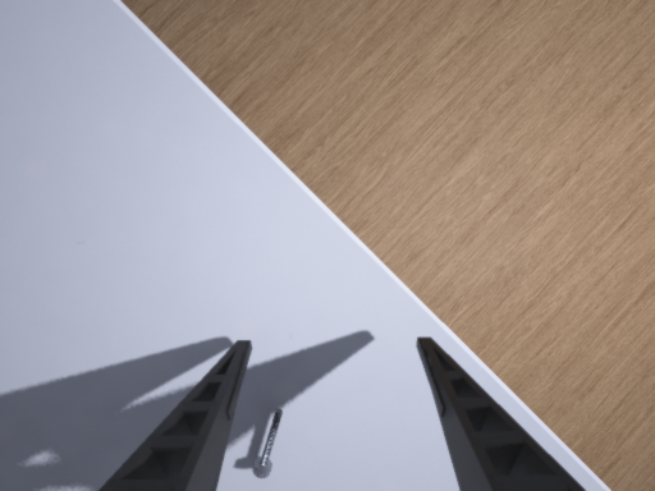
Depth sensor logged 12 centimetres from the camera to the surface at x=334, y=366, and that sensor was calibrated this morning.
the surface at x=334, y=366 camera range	12 centimetres.
